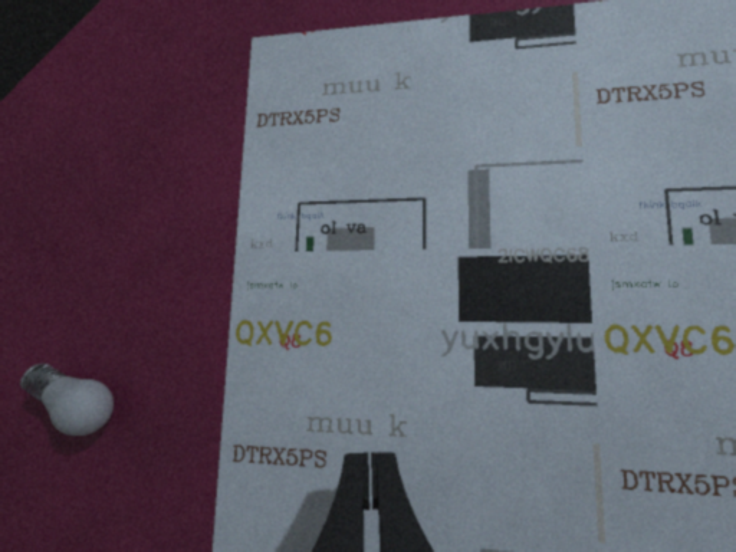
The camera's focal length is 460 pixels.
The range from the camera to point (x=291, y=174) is 0.186 m.
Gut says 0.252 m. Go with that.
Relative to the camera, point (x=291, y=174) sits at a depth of 0.186 m.
